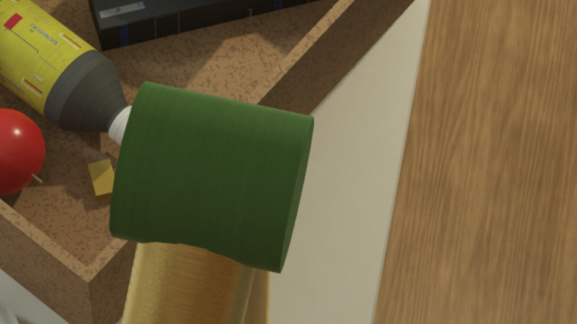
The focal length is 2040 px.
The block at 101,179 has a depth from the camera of 1.58m.
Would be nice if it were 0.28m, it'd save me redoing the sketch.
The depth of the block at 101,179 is 1.58m.
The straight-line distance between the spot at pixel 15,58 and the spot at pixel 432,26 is 1.26m.
